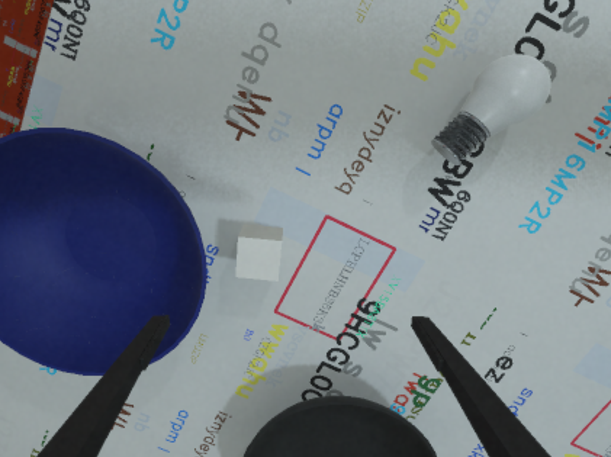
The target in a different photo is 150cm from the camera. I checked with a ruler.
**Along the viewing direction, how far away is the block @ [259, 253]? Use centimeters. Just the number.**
25.6

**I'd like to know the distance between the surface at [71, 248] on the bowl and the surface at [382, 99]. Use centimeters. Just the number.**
27.1

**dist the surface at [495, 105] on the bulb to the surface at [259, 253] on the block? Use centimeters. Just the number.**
18

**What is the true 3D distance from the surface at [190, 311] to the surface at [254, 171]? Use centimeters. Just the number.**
11.4

